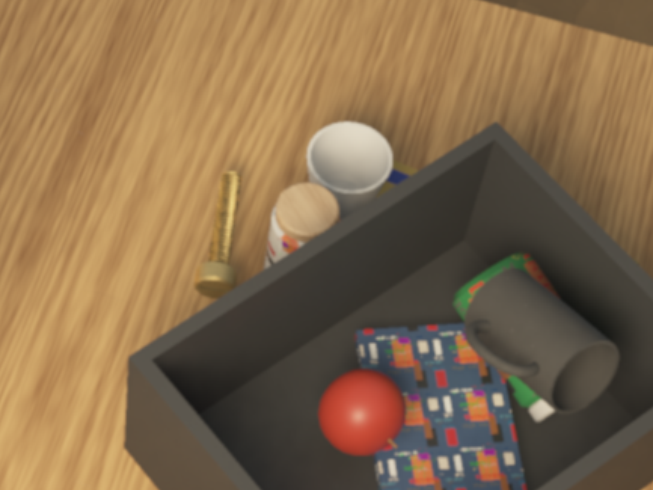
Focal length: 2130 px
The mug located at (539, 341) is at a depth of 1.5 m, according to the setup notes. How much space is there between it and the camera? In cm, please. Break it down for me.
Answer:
Distance from the camera = 150.0 cm (your figure)
No estimate is needed, so the answer is 150.0 cm.
